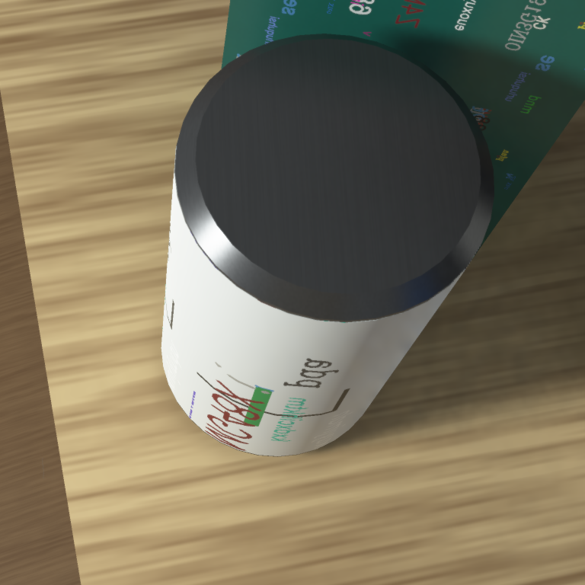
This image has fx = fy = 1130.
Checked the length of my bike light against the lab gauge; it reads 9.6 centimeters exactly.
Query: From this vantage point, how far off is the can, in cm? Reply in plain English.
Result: It's roughly 22.2 centimeters from the lens.
